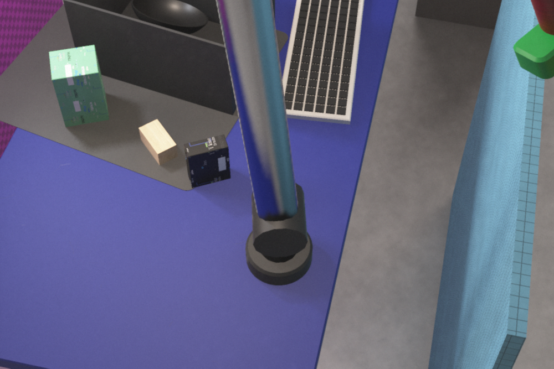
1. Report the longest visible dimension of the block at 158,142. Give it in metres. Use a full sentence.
The longest visible dimension of the block at 158,142 is 0.07 metres.
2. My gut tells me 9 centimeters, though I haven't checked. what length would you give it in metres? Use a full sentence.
The overall length of the block at 158,142 works out to 0.07 metres.
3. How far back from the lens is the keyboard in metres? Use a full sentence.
The z-distance from the camera to the keyboard is 1.71 metres.
